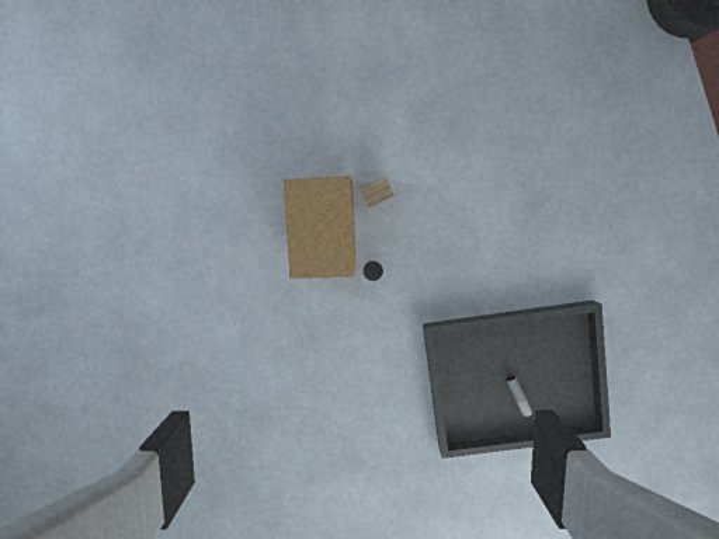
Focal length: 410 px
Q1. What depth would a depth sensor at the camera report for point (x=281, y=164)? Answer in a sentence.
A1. It's roughly 41 cm from the lens.

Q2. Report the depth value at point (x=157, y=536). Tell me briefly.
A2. Somewhere near 47.3 cm.

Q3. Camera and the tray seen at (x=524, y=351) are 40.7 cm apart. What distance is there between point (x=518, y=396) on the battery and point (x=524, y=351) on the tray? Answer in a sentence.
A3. It comes to 4.5 cm.

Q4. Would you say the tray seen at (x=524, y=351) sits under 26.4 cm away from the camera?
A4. no

